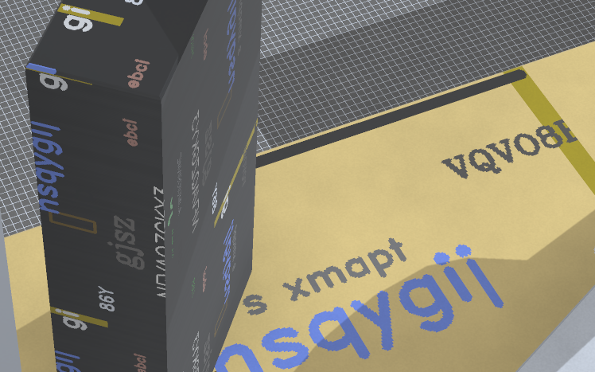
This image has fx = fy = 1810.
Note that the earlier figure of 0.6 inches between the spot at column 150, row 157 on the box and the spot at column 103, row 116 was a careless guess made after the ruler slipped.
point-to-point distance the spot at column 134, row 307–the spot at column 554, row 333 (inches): 5.7
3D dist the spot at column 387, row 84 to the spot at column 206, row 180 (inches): 54.8
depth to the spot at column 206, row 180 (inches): 20.8
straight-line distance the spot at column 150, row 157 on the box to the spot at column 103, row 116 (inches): 0.7
